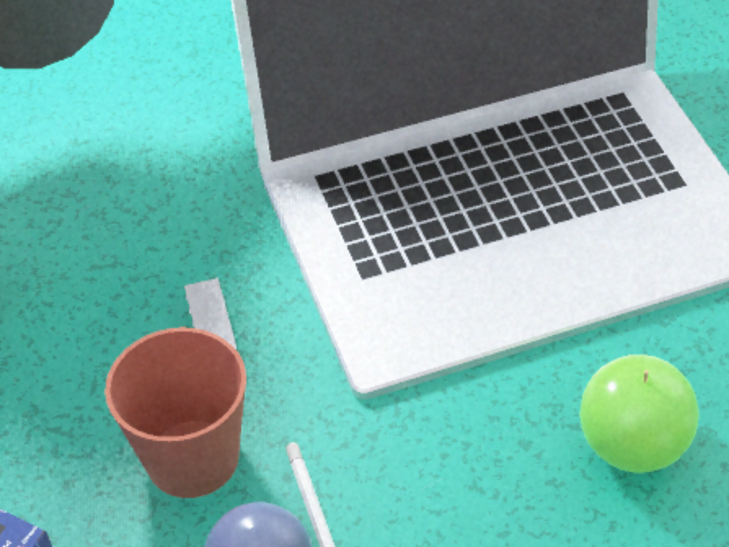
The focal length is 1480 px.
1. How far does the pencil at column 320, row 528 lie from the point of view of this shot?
94.4 cm
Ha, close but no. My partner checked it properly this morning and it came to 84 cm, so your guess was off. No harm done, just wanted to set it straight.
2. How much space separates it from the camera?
84 cm
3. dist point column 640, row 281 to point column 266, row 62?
28 cm
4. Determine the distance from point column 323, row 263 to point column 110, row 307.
14 cm
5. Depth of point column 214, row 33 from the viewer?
113.1 cm
